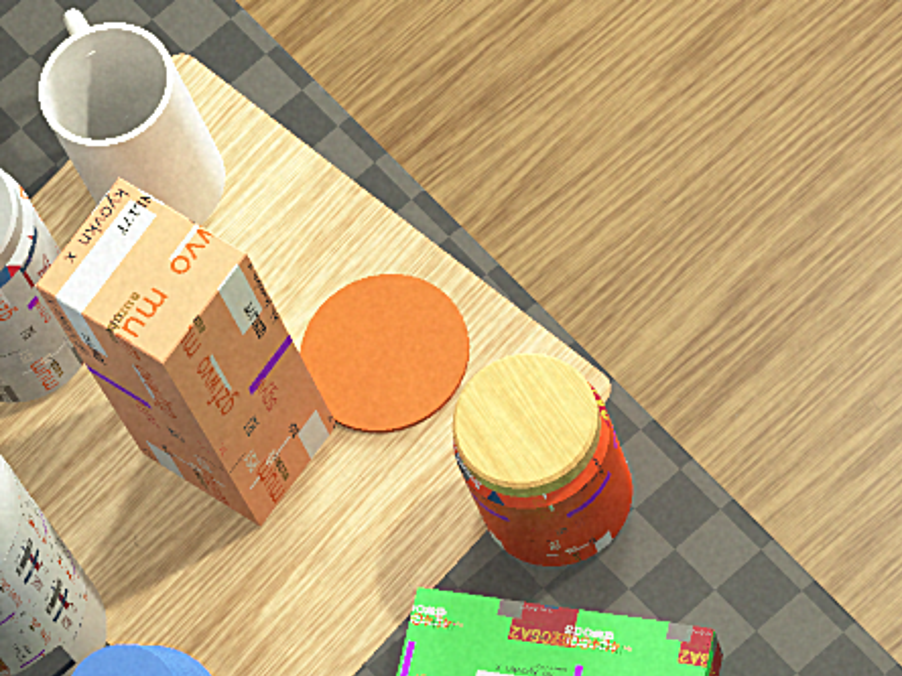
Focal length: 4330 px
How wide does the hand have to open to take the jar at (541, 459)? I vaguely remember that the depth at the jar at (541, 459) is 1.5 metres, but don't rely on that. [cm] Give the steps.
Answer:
Distance ≈ 203.9 cm
Edge pixels: (468, 487), (612, 432)
Size in the image = √((612 − 468)² + (487 − 432)²) = 154 px
Actual size = distance × size in the image / focal length = 203.9 × 154 / 4330 = 7.3 cm
